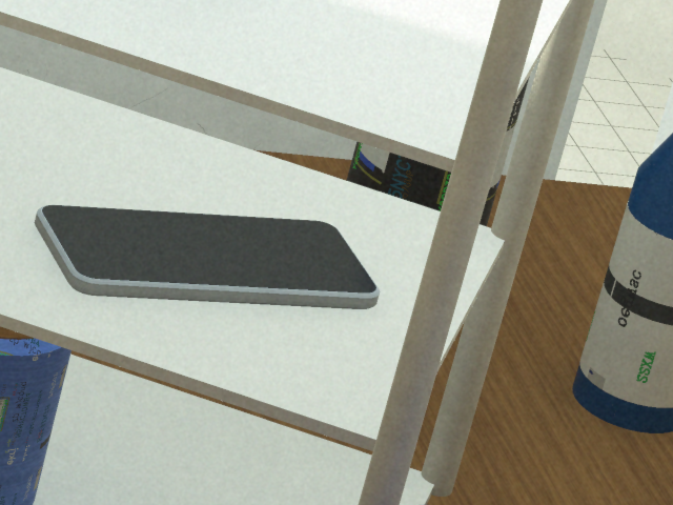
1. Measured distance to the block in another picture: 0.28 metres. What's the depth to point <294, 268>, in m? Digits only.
2.02
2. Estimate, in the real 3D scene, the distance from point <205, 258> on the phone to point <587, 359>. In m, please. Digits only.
0.34
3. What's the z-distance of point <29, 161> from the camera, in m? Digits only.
2.07
